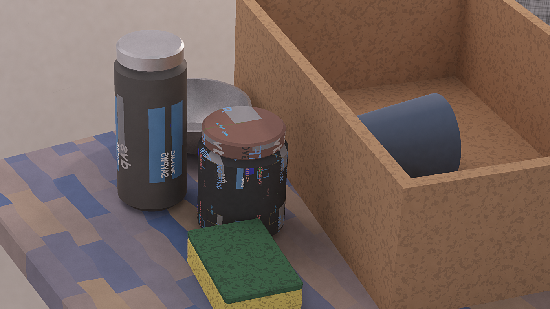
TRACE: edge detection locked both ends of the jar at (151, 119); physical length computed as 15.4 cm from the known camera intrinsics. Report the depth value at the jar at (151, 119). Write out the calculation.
True span = 15.4 cm, as given
Edges: (150, 29), (150, 211)
Apparent span = 211 − 29 = 182 px
Focal length ≈ 1180 px
Depth = focal length × true span ÷ apparent span = 1180 × 15.4 ÷ 182 = 99.8 cm
